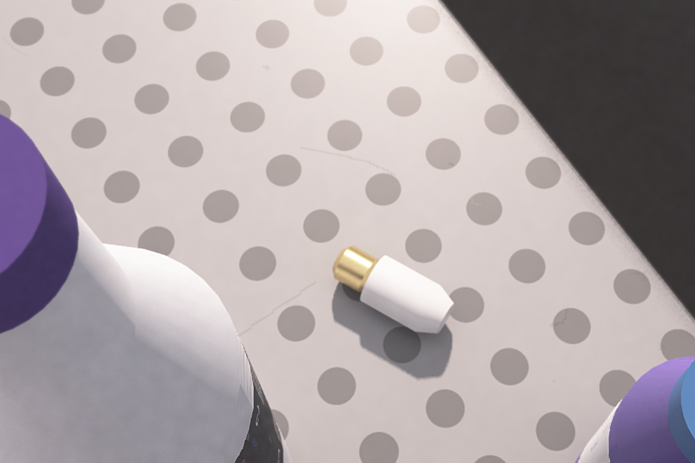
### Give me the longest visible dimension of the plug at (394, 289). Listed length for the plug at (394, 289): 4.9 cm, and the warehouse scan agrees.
4.9 cm

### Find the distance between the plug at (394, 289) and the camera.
Approx. 42.4 cm

